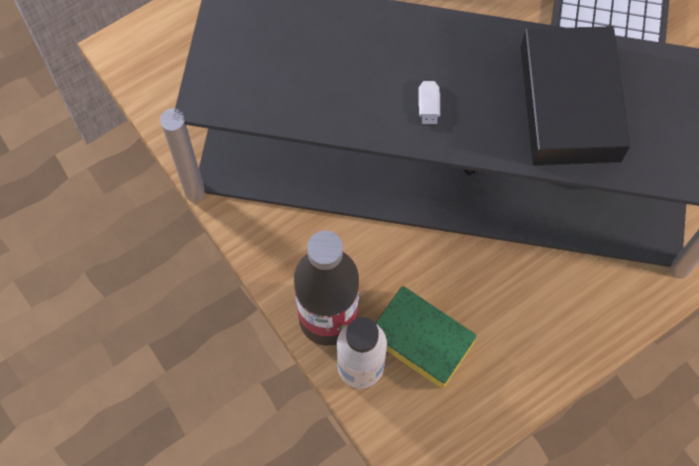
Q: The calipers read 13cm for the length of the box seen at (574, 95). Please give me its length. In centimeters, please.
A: 13cm
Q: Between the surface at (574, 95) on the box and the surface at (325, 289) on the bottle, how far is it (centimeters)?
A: Around 29cm
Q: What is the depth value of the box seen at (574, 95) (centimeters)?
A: Around 117.3cm
